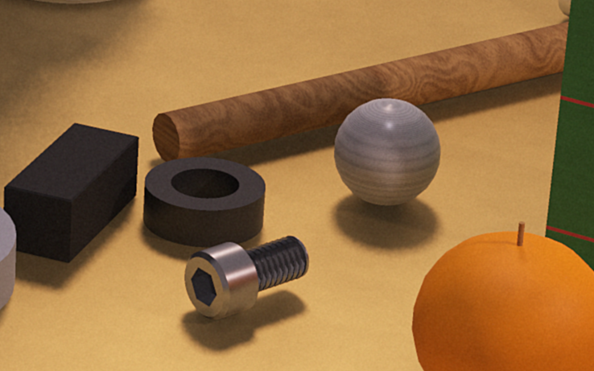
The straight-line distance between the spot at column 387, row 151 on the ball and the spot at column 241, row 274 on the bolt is 13 cm.
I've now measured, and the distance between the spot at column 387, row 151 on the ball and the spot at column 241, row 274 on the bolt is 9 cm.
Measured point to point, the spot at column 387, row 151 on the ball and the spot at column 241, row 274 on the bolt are 9 cm apart.
